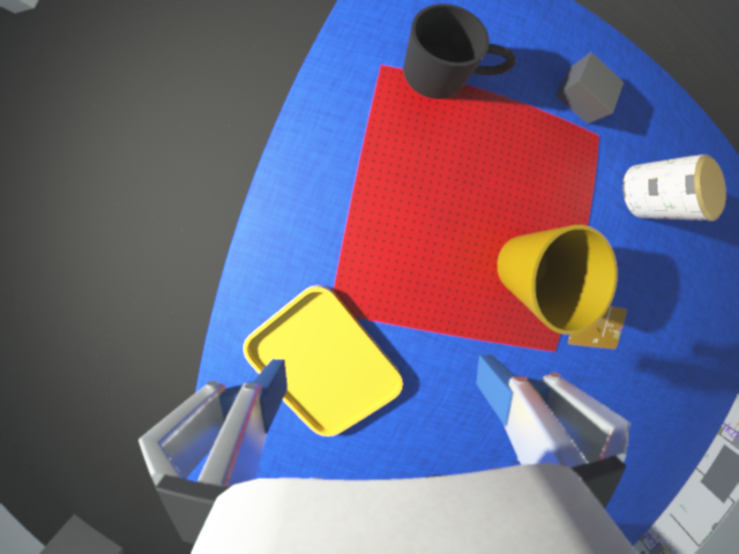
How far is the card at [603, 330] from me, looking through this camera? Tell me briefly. Roughly 335 millimeters.
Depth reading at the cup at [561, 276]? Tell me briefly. Roughly 290 millimeters from the viewpoint.
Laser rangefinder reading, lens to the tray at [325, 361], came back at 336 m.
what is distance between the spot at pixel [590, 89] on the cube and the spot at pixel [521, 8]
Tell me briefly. I'd say 142 millimeters.
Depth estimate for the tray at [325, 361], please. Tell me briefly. About 336 millimeters, going by the photo. Is 336 m a typo?
